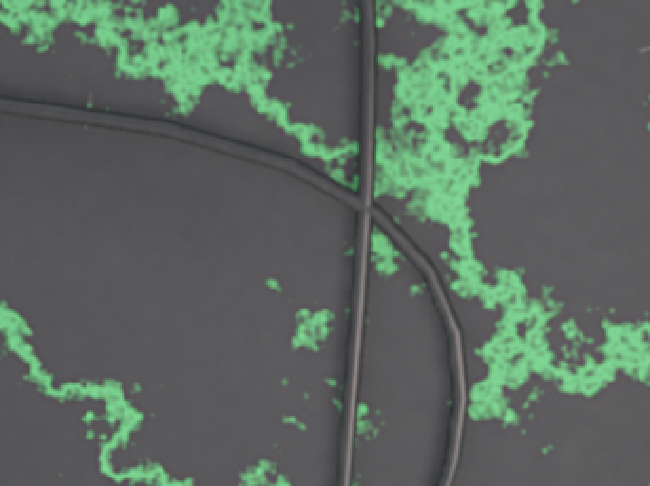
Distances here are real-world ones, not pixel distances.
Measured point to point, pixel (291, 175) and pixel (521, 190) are 5.3 cm apart.
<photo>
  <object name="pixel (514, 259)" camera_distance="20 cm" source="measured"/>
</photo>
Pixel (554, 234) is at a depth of 19.8 cm.
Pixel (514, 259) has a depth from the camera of 20 cm.
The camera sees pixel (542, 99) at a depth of 19.3 cm.
